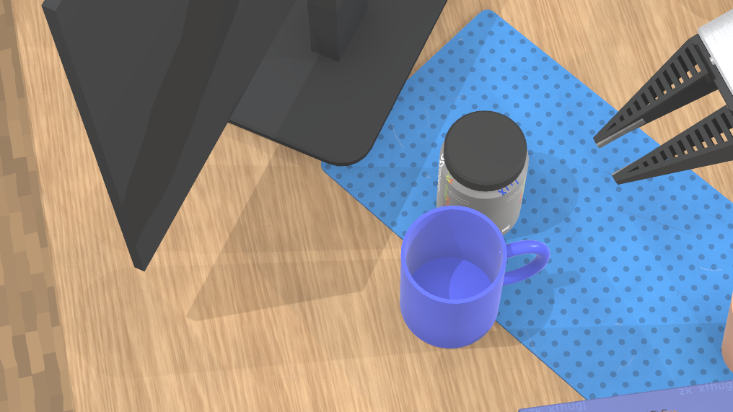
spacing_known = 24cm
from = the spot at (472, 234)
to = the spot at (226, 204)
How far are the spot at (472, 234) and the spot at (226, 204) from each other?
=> 24cm
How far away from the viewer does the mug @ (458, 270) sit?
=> That's 150.8cm.
